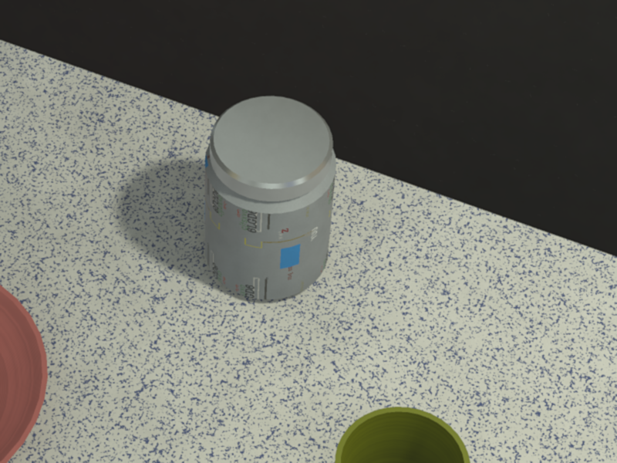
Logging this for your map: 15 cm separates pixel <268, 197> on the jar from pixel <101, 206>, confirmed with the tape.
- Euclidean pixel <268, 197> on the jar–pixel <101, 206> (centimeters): 15
